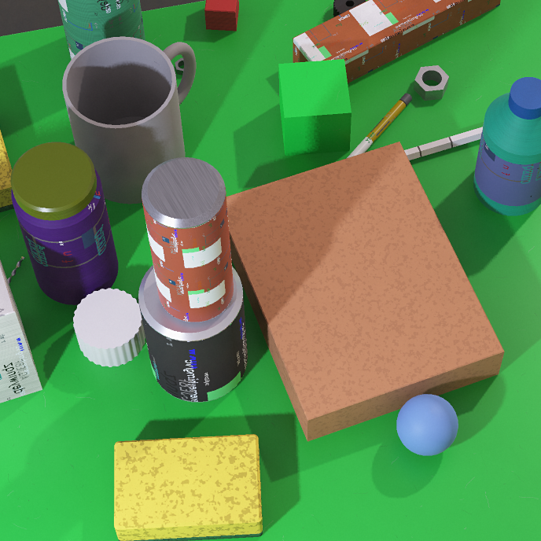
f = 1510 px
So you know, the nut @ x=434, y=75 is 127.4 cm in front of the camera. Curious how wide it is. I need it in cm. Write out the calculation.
Distance from the camera = 127.4 cm, as given
Edge pixels: (414, 82), (447, 82)
Size in pixels = 447 - 414 = 33 px
Actual size = distance from the camera × size in pixels / focal length = 127.4 × 33 / 1510 = 2.8 cm
